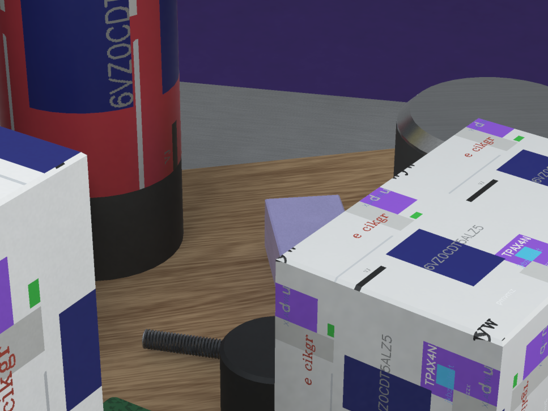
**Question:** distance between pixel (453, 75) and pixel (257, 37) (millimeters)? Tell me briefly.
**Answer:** Somewhere around 415 millimeters.

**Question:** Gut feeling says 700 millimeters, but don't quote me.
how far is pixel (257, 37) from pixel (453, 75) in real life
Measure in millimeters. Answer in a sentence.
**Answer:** They're about 415 millimeters apart.

